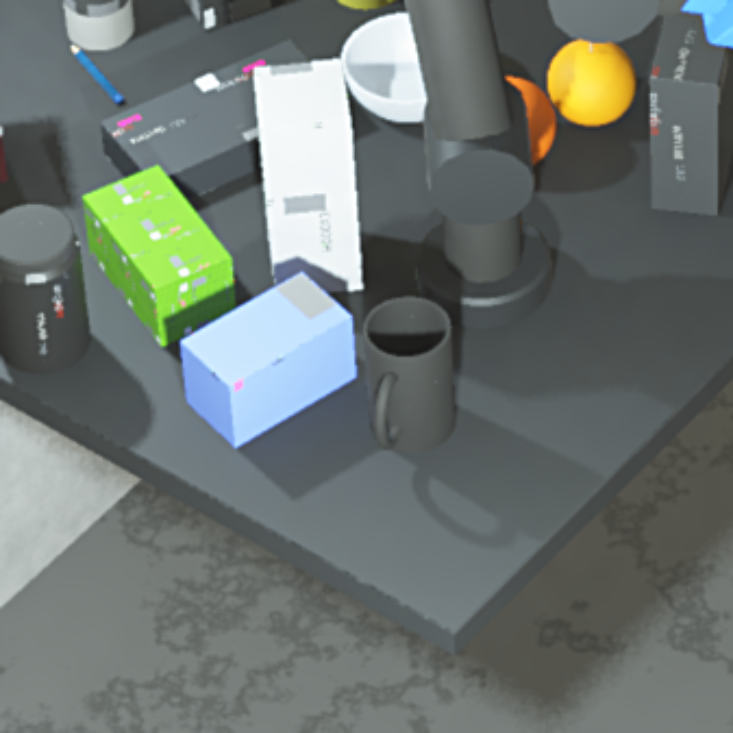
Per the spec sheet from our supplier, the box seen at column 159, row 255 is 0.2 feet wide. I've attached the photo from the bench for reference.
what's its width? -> 0.2 feet.
